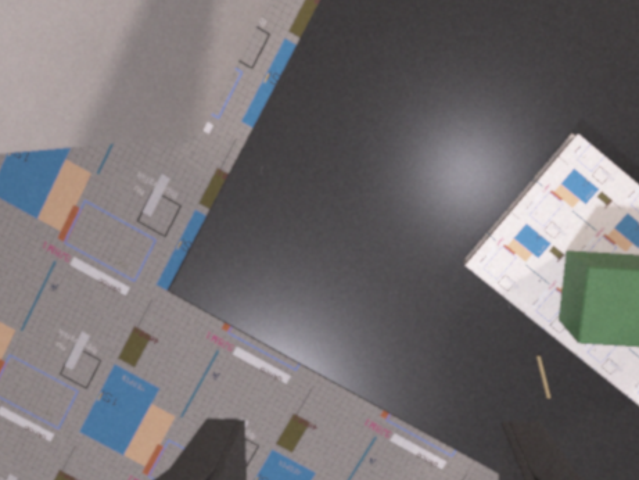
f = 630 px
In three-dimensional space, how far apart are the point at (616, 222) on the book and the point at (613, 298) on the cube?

About 7 centimetres apart.

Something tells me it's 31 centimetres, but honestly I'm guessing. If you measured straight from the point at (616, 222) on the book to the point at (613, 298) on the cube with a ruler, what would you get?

That's roughly 7 centimetres.

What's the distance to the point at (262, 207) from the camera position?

Looks like 49 centimetres.

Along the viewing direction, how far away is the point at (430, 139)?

Estimated at 47 centimetres.

